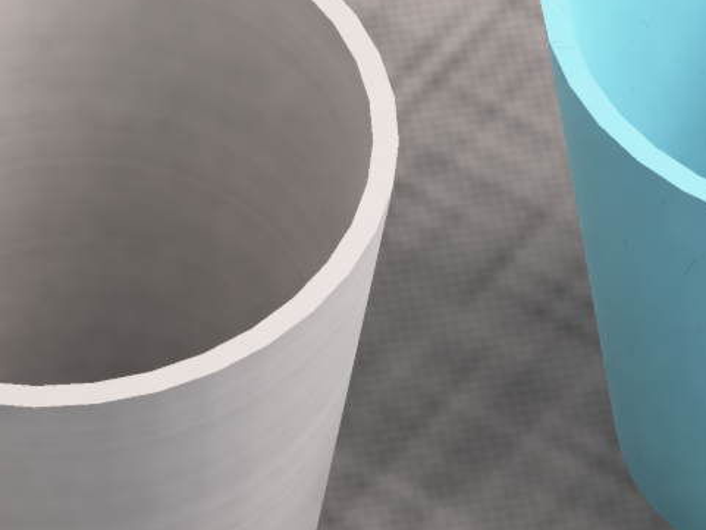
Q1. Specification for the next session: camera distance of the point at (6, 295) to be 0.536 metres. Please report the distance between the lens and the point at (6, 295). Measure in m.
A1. 0.633

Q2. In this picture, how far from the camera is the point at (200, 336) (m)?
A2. 0.635

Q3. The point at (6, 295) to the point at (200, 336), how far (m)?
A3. 0.026

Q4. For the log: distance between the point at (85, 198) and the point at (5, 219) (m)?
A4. 0.011

